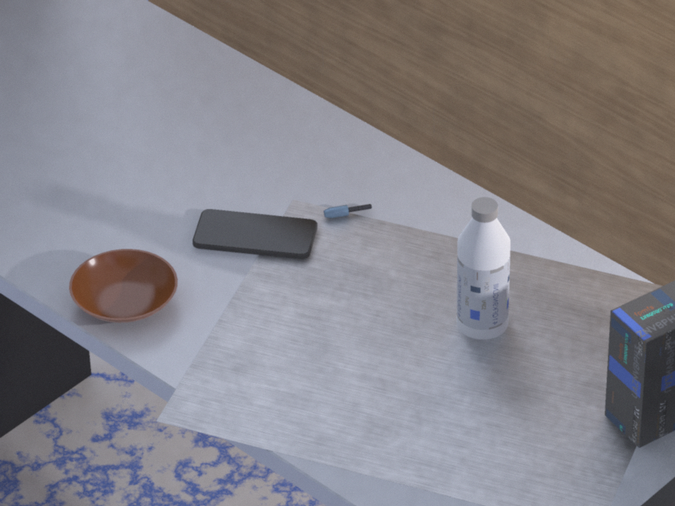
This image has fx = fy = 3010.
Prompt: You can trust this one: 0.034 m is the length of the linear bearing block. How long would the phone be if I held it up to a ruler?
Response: Roughly 0.14 m at its longest.

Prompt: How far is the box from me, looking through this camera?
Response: Approximately 3.29 m.

